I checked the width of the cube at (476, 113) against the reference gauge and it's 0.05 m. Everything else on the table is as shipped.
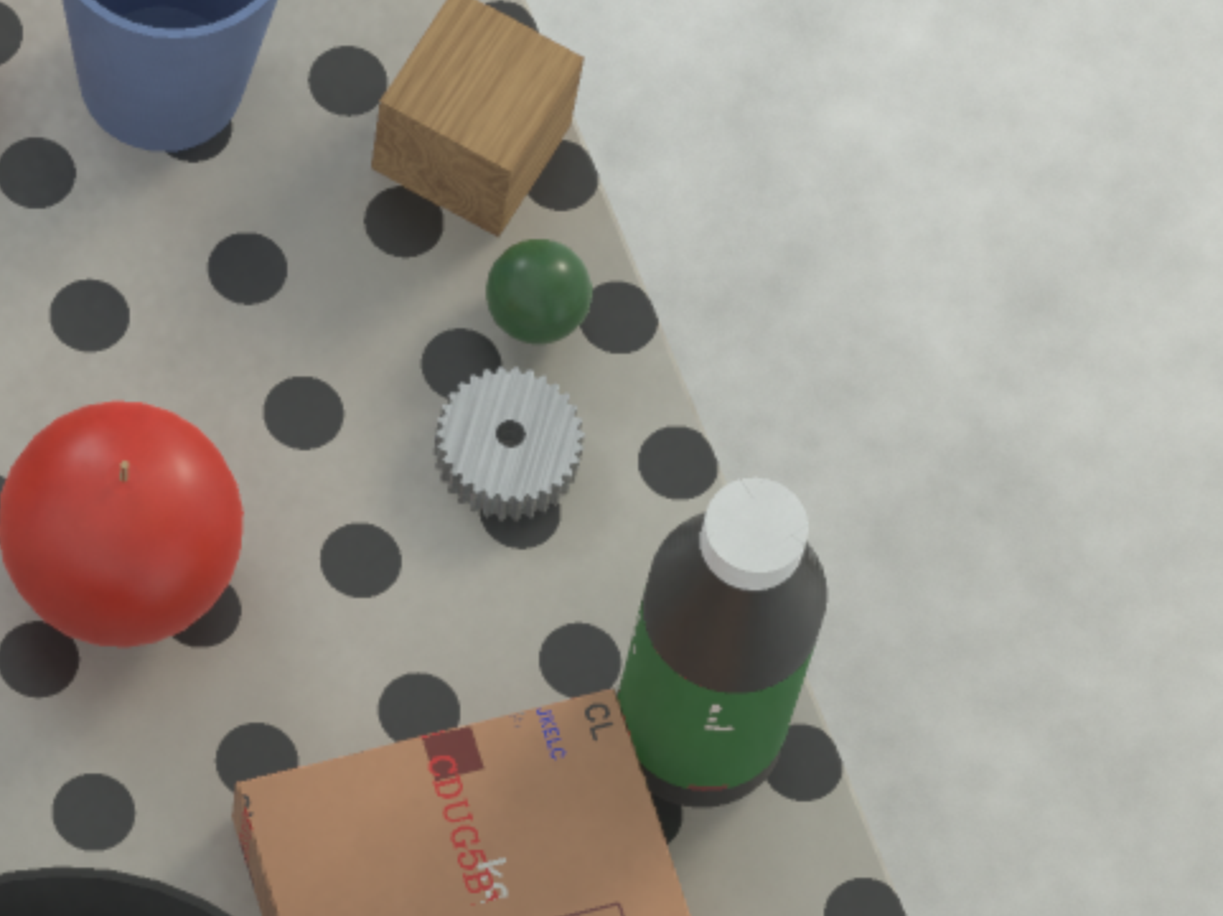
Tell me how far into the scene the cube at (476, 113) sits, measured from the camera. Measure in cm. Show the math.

True size ≈ 5.0 cm (given)
Endpoints: (400, 70), (549, 152)
Size in pixels = sqrt((549 - 400)^2 + (152 - 70)^2) = 170 px
Focal length ≈ 6590 px
Depth = focal length * true size / size in pixels = 6590 * 5.0 / 170 = 193.8 cm
